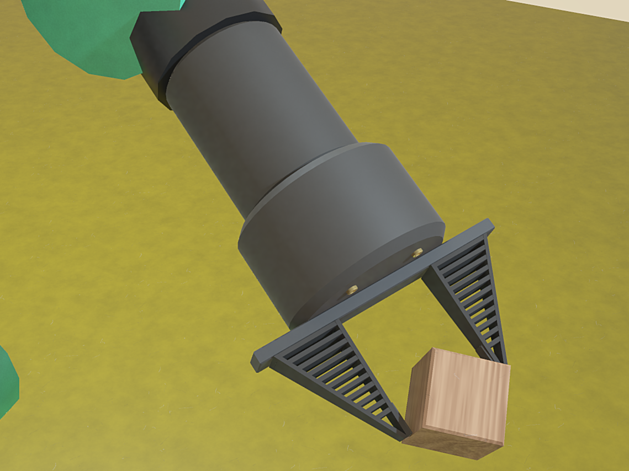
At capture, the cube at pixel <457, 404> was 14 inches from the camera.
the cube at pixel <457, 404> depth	14 inches
